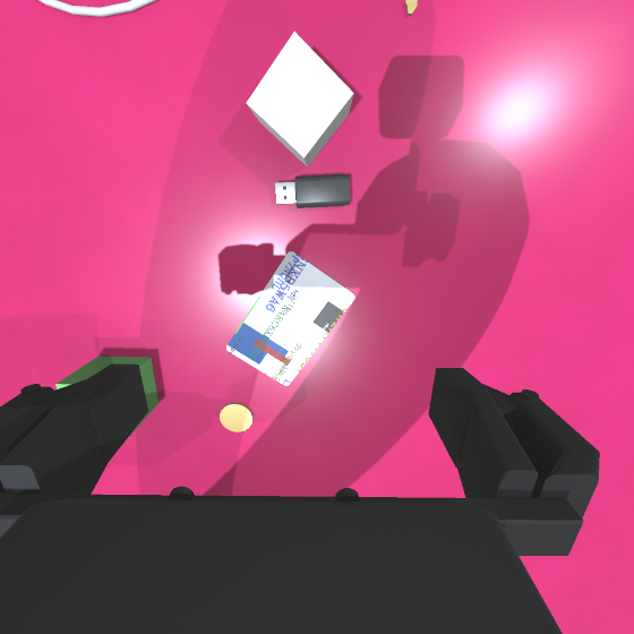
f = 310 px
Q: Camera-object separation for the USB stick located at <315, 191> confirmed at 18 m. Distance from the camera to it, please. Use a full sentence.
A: About 18.3 centimetres, going by the photo. Is 18 m a typo?
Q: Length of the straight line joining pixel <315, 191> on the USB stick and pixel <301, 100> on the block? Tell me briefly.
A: That's roughly 4.7 centimetres.
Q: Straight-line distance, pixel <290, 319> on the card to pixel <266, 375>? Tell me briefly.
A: 4.8 centimetres
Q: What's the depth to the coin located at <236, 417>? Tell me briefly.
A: The depth is 24.3 centimetres.
